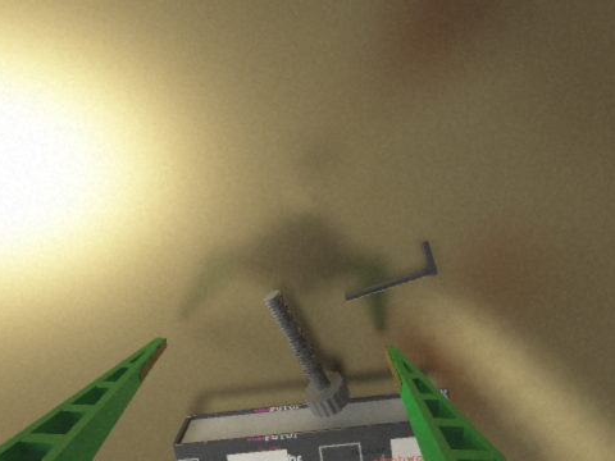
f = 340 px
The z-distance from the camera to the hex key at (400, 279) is 14.6 cm.
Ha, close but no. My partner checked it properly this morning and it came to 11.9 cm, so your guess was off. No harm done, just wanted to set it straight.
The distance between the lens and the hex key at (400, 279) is 11.9 cm.
